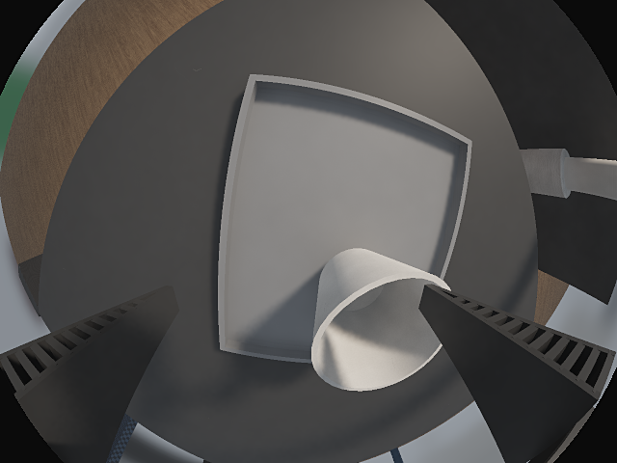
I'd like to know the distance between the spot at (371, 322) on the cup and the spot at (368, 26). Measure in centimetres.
26.4 cm
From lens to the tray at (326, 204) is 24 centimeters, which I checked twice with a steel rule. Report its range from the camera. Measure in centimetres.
24 cm
